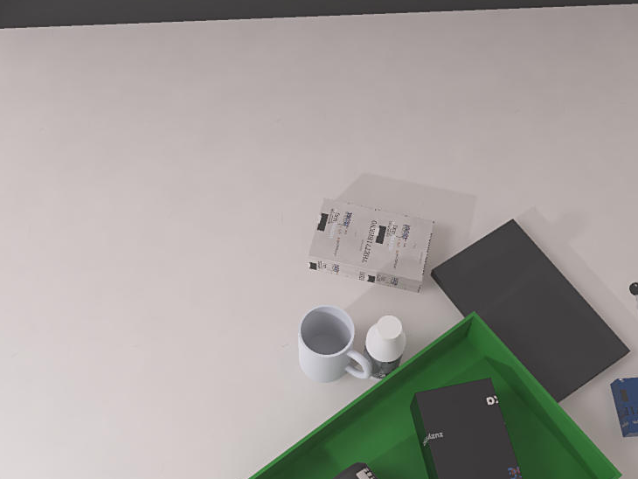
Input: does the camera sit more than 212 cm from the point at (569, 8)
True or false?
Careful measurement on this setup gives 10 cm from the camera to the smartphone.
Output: false
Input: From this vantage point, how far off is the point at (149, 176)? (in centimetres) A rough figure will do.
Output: 123 cm
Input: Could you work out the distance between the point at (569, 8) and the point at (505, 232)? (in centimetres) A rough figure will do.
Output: 46 cm
